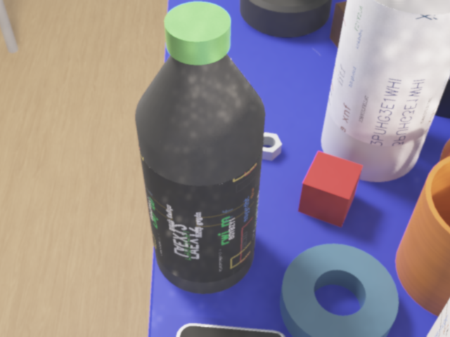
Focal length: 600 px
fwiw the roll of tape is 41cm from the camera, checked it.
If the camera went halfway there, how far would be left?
20.5cm.
